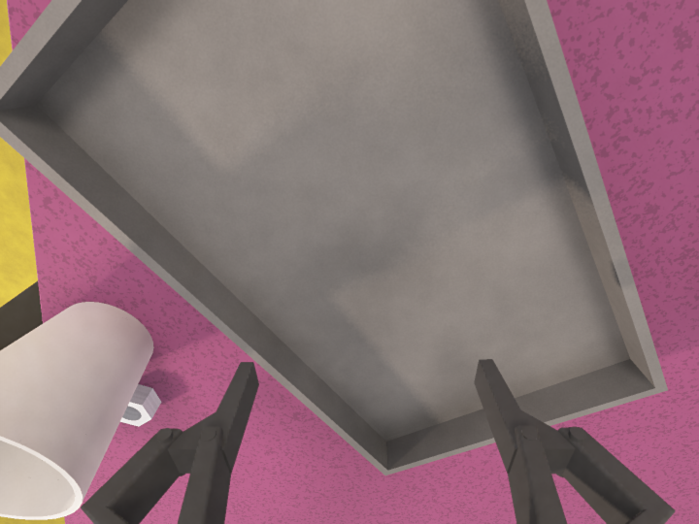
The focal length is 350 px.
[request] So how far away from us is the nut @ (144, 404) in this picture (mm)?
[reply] 227 mm
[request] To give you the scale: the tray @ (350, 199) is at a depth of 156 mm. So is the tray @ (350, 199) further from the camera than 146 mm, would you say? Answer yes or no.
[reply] yes
